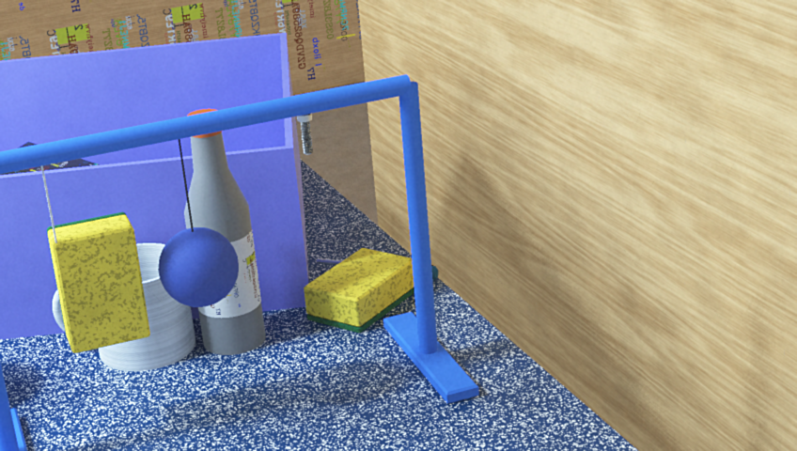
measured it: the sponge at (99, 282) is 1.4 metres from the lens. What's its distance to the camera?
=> 1.4 metres
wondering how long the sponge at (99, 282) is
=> 0.126 metres
